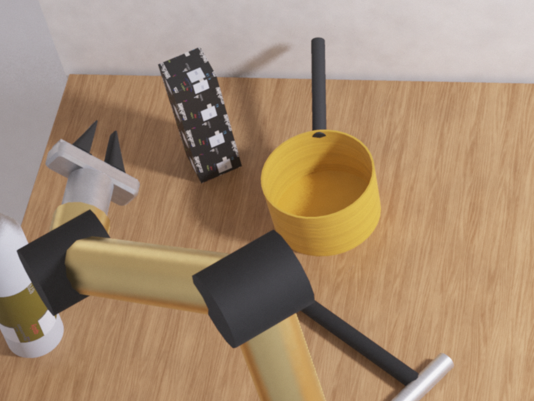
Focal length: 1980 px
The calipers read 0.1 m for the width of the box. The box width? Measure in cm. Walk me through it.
Physical span = 10.0 cm (as stated)
So the width is 10.0 cm.
